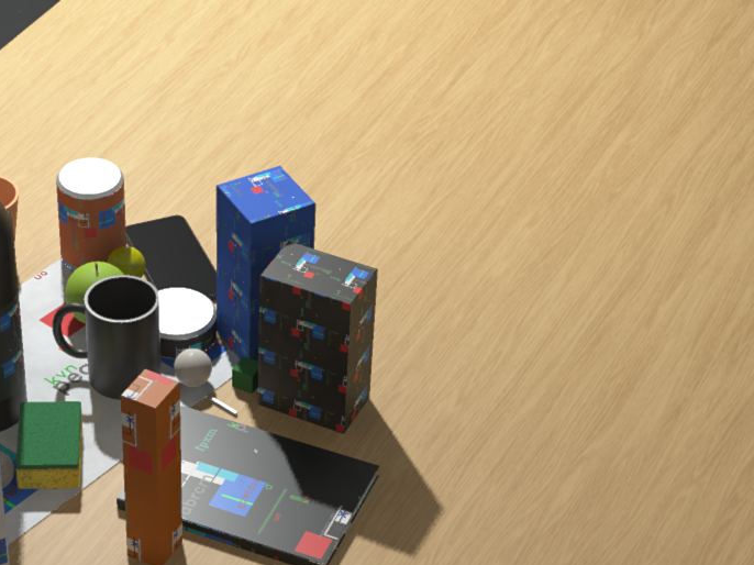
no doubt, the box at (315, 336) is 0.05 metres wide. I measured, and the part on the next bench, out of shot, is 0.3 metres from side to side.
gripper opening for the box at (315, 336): 0.05 metres
